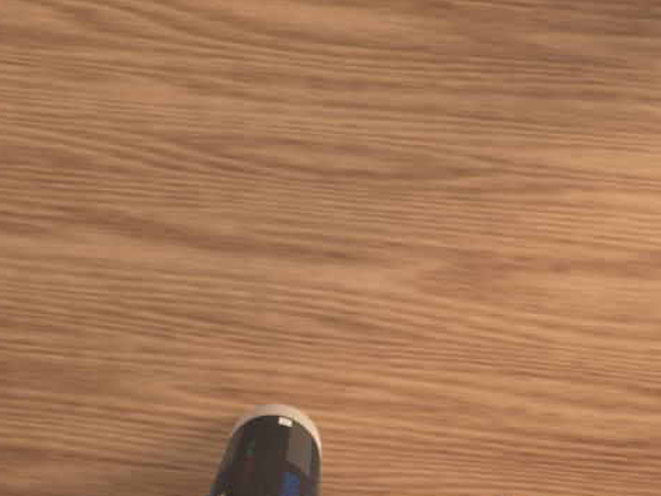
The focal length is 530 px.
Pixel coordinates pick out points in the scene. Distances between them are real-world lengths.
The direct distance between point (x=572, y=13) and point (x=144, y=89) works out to 24.1 cm.
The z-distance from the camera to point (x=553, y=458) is 32.7 cm.
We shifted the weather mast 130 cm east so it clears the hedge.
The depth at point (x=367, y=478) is 32.9 cm.
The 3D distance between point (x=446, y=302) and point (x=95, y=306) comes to 21 cm.
